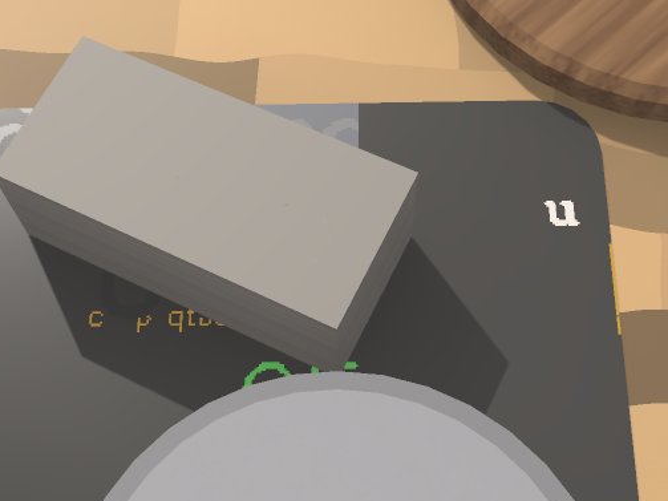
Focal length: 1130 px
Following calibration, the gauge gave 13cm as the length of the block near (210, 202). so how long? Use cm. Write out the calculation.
Actual size = 13.0 cm (given)
No estimate is needed, so the answer is 13.0 cm.
